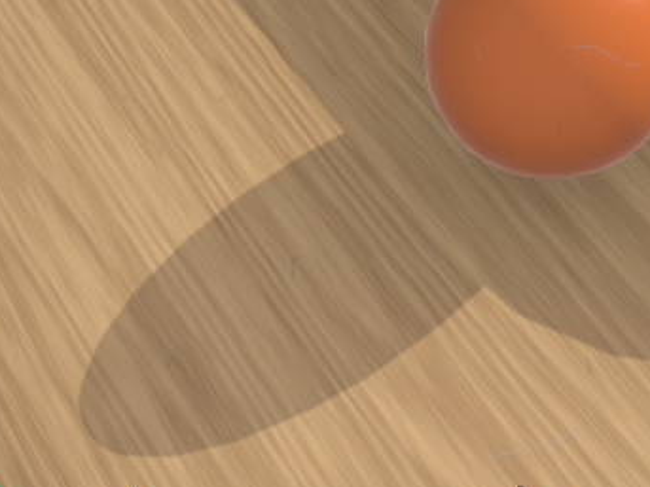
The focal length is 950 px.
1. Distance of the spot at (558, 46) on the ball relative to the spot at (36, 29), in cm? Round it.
roughly 11 cm
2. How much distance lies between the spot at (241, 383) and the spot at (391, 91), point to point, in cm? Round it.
roughly 6 cm
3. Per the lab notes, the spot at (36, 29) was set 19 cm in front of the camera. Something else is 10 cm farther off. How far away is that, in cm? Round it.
29 cm
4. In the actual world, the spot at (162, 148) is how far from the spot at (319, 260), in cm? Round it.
roughly 4 cm
